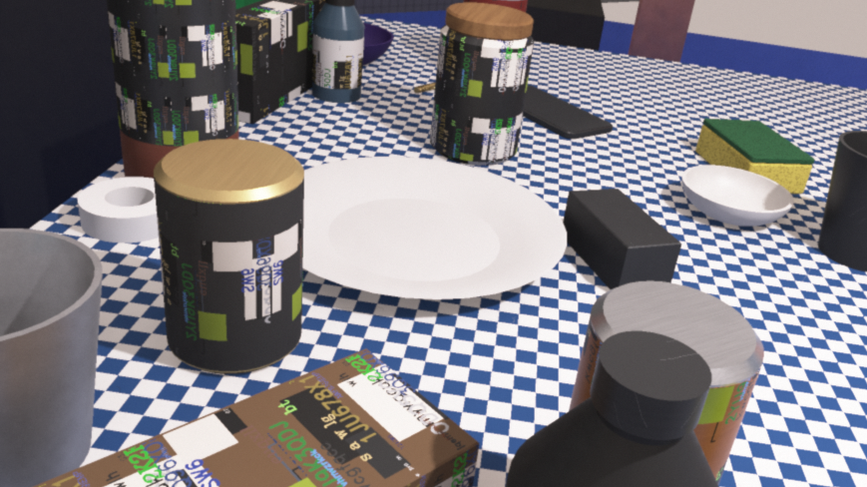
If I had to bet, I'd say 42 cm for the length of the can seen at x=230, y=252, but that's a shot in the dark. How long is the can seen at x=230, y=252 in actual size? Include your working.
Distance ≈ 42.1 cm
Opposite edges: (228, 139), (228, 373)
Span in pixels = 373 - 139 = 234 px
Focal length ≈ 780 px
Actual span = distance × span in pixels / focal length = 42.1 × 234 / 780 = 12.6 cm
